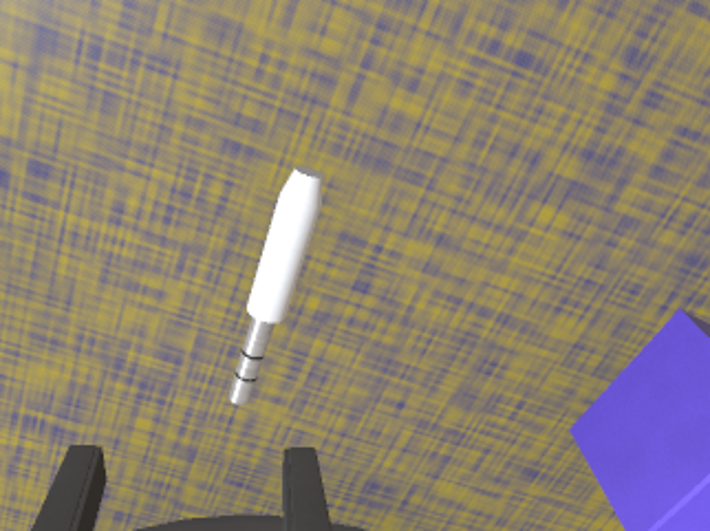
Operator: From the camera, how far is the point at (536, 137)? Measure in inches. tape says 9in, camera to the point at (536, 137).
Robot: 9in.
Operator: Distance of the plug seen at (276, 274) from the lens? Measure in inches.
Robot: 8.9in.
